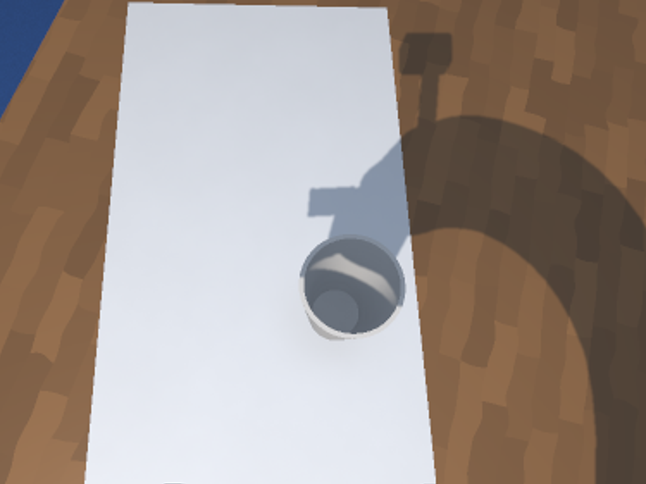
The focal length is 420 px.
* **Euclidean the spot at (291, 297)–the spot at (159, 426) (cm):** 14.9
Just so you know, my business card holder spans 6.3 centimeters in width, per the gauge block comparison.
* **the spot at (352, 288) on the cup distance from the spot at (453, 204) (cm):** 13.9
